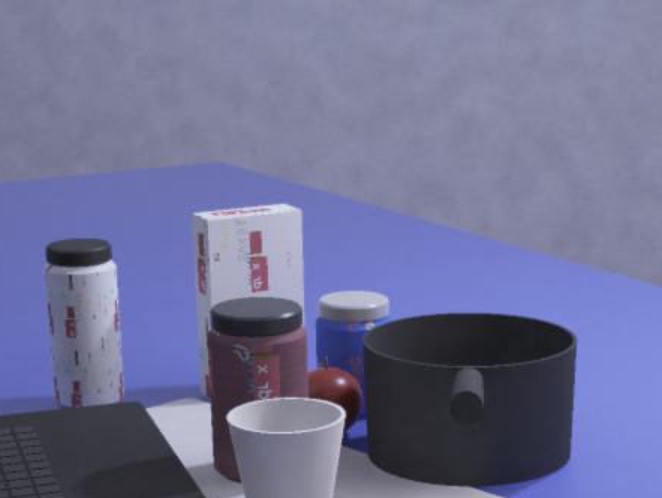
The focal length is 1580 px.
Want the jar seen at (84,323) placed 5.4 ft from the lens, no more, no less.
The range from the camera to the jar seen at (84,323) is 4.5 ft.
